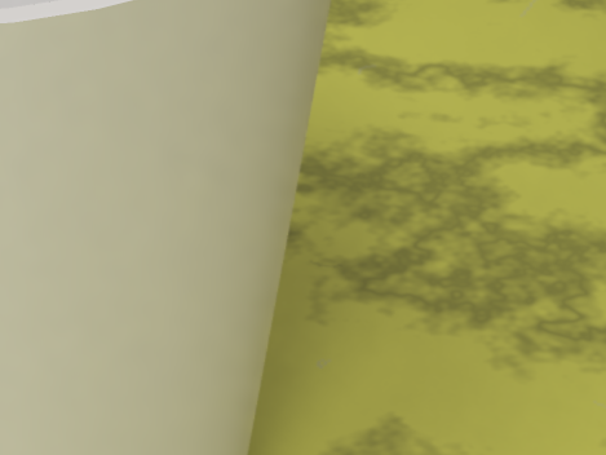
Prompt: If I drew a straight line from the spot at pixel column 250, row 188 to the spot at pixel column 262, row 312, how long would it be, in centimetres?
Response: 2.4

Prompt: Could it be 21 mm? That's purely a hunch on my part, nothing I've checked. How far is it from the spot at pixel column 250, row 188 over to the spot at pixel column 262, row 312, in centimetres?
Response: 2.4

